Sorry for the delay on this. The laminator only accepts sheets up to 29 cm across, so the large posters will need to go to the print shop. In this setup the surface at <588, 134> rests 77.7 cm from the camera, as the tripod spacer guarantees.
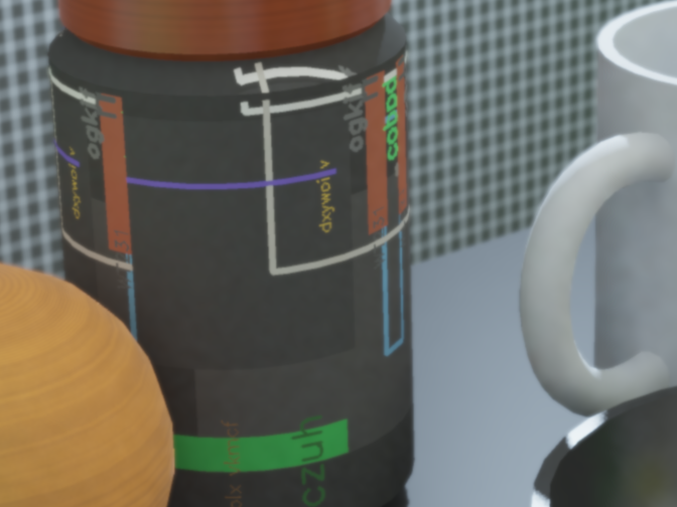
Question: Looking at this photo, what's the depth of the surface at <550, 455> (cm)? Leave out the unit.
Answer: 31.7

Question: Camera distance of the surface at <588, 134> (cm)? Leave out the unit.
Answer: 77.7

